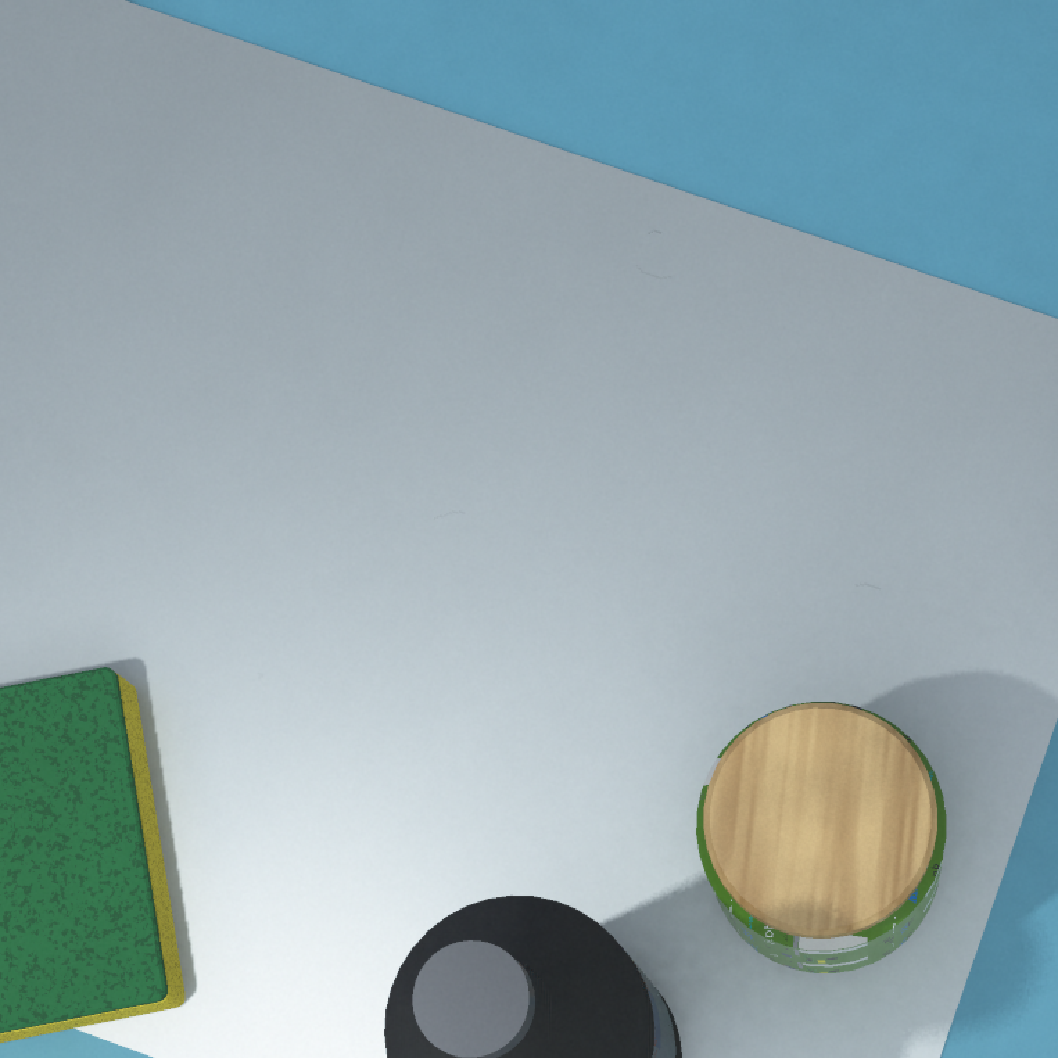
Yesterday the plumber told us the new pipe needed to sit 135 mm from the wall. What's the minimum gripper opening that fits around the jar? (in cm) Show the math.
Depth ≈ 110.2 cm
Opposite edges: (698, 837), (944, 837)
Apparent size = 944 − 698 = 246 px
Focal length ≈ 3540 px
Physical size = depth × apparent size ÷ focal length = 110.2 × 246 ÷ 3540 = 7.7 cm
